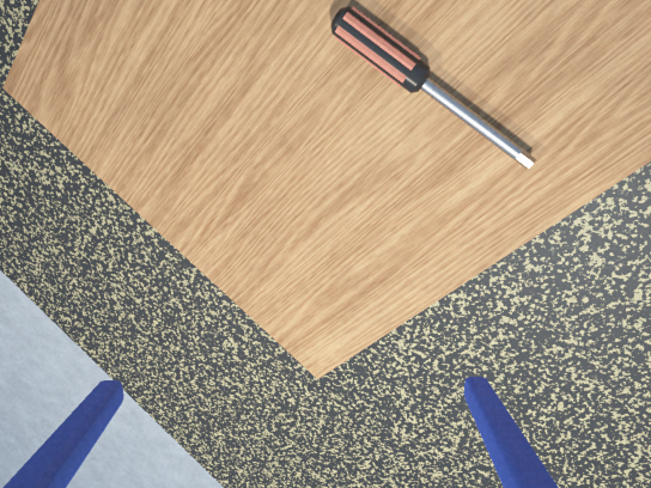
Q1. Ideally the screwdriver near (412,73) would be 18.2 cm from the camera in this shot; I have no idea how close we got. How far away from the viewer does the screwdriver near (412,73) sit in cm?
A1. 28.4 cm.

